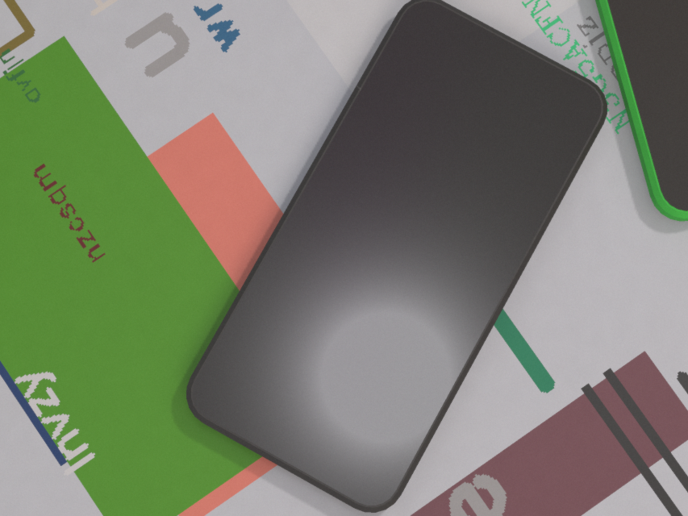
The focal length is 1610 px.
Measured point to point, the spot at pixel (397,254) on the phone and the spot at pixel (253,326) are 1.8 in apart.
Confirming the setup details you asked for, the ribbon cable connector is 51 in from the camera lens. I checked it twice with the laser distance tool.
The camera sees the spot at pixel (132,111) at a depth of 19 in.
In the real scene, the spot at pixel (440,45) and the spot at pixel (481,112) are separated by 0.9 in, point to point.
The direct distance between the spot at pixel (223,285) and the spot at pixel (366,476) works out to 2.8 in.
